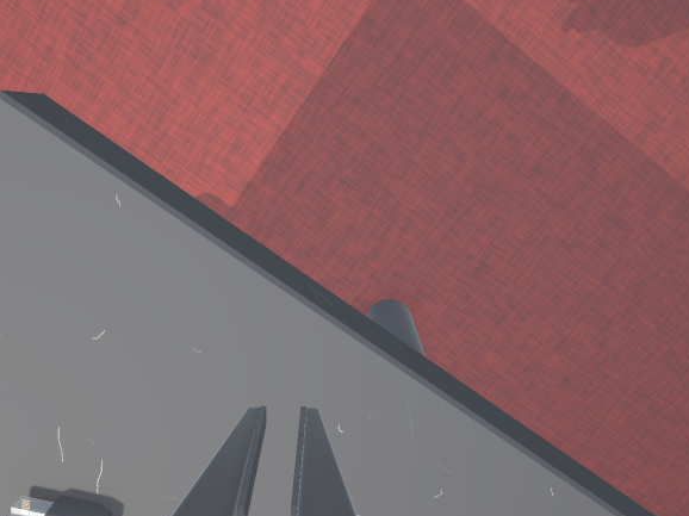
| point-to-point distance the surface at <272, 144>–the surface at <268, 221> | 139 millimetres |
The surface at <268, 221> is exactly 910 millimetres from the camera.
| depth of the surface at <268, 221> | 910 millimetres |
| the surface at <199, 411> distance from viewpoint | 209 millimetres |
